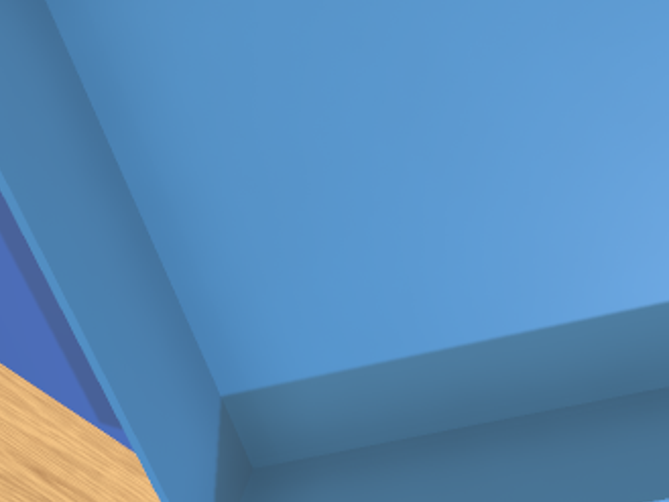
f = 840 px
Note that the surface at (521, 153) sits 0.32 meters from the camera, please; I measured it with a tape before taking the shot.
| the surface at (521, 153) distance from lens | 0.32 meters |
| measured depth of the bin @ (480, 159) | 0.324 meters |
